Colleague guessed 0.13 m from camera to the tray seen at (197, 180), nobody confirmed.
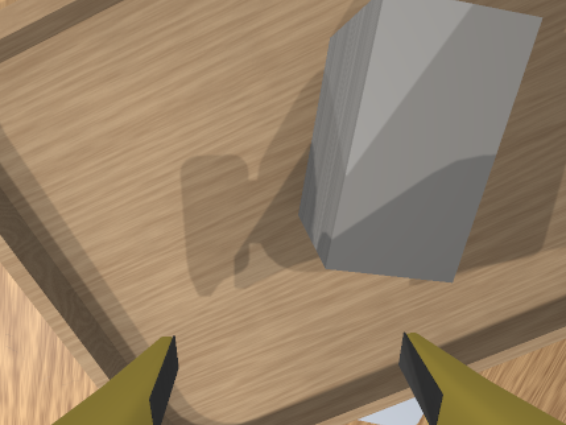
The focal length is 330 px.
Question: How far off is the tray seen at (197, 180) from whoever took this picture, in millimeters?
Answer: Around 151 millimeters.

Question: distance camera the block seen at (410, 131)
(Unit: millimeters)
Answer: Around 95 millimeters.

